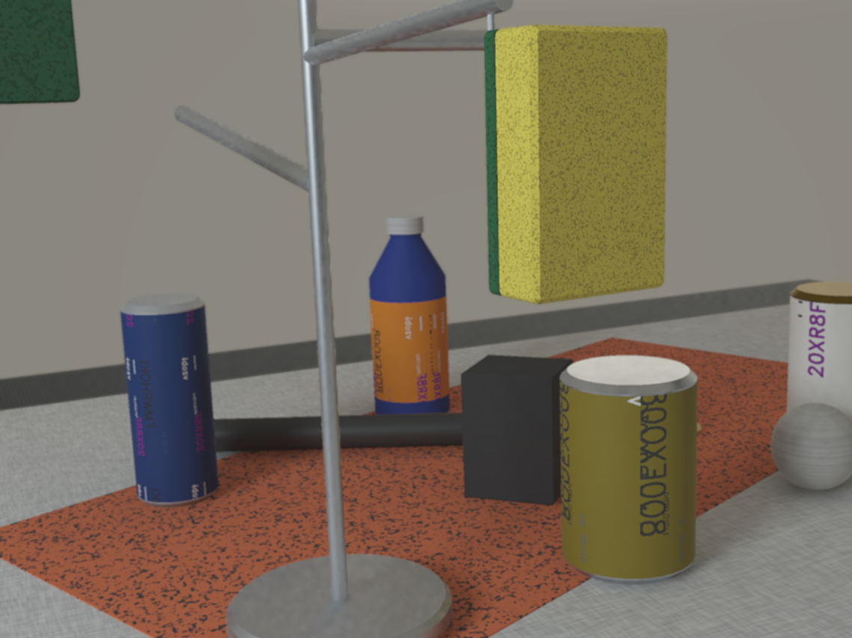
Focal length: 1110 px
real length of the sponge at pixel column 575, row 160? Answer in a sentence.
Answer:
The true length of the sponge at pixel column 575, row 160, not its pixel size, is 93 millimetres.
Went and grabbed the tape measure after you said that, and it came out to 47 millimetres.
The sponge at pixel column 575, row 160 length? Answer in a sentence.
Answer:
The span of the sponge at pixel column 575, row 160 along its longest direction is 47 millimetres.
